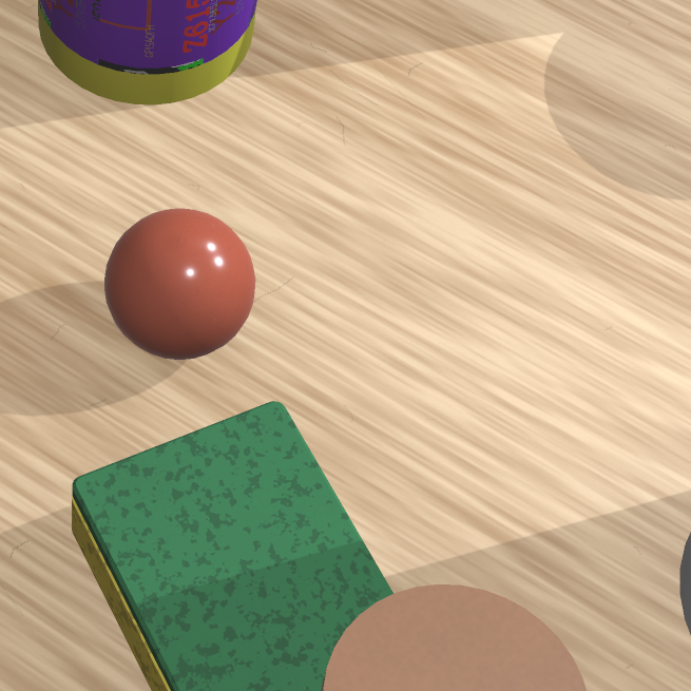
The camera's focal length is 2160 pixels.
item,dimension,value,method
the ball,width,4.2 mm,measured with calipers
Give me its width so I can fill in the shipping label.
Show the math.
4.2 mm can't be right, so I'll go by the picture.
Depth ≈ 60.0 cm
Opposite edges: (104, 283), (254, 283)
Apparent size = 254 − 104 = 150 px
Physical size = depth × apparent size ÷ focal length = 60.0 × 150 ÷ 2160 = 4.2 cm
